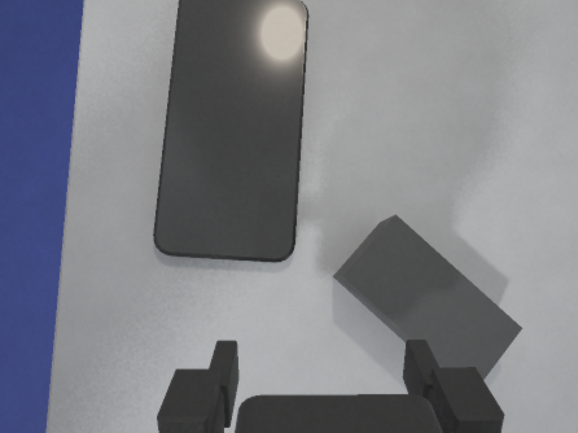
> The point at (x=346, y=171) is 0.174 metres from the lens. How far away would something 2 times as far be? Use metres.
0.348 meters
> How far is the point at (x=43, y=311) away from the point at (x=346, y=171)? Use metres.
0.56 meters
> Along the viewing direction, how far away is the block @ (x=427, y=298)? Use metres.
0.148 meters
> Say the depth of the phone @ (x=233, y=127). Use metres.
0.167 meters
